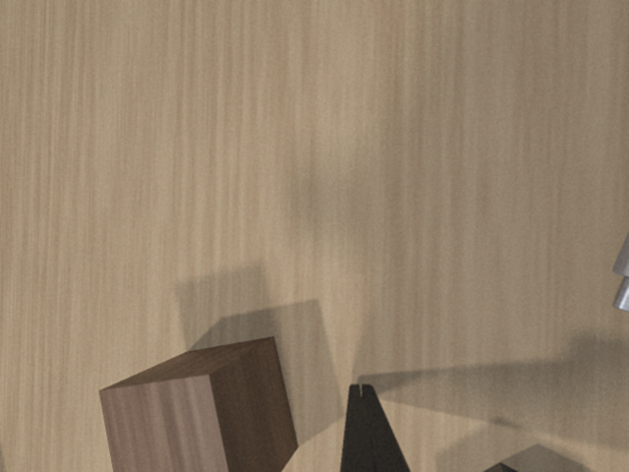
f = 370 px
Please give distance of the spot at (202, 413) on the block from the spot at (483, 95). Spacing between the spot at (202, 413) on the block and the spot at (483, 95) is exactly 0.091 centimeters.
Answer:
I think there's been a mix-up: it looks like 10 centimeters, not 0.091 centimeters.
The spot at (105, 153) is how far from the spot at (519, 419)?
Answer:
They're about 15 centimeters apart.
